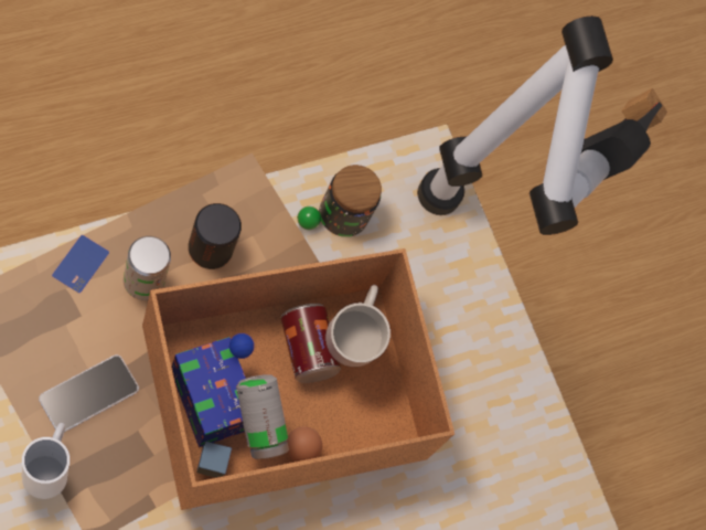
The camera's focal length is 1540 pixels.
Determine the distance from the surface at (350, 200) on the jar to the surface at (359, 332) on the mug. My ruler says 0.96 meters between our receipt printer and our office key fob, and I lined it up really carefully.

0.21 meters.

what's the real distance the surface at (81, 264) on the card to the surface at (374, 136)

1.38 meters.

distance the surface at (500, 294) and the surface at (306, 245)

0.34 meters.

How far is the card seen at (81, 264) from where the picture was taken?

2.45 meters.

